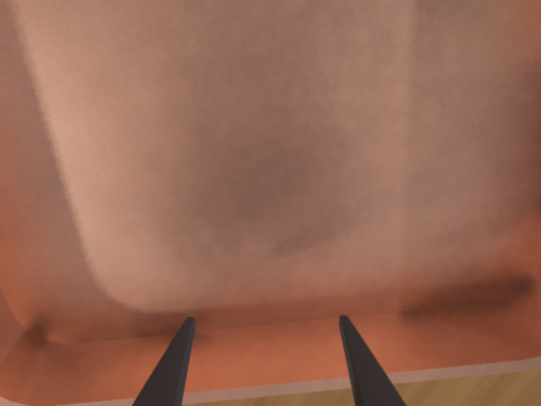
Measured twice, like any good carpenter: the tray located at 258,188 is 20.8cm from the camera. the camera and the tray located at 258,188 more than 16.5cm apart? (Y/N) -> Y.
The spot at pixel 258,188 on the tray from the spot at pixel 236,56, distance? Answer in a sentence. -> I get 5.6cm.
